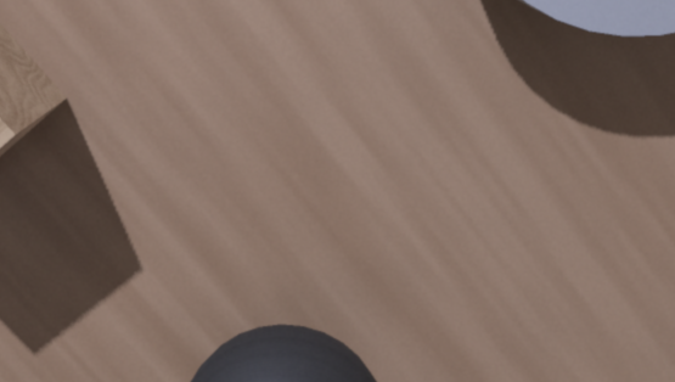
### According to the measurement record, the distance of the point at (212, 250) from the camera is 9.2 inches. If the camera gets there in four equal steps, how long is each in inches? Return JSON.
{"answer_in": 2.3}

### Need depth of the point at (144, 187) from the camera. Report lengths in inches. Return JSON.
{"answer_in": 9}

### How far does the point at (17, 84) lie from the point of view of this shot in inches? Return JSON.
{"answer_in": 7.9}

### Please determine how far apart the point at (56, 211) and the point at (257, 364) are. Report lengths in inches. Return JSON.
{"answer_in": 2.7}

